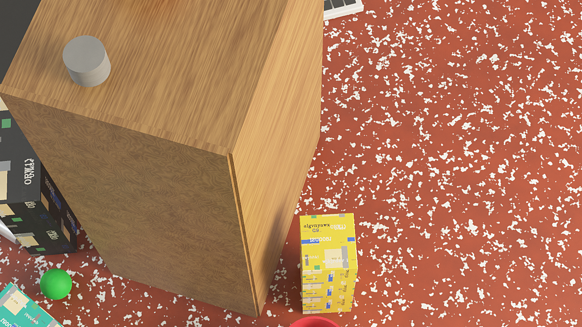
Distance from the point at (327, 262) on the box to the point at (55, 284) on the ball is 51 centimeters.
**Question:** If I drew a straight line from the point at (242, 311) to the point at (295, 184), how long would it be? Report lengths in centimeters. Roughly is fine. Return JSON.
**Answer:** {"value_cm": 24}

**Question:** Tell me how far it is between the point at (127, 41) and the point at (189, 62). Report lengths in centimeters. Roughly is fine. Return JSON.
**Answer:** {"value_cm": 8}

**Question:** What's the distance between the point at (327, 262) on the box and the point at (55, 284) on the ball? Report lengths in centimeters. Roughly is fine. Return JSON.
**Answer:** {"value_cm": 51}

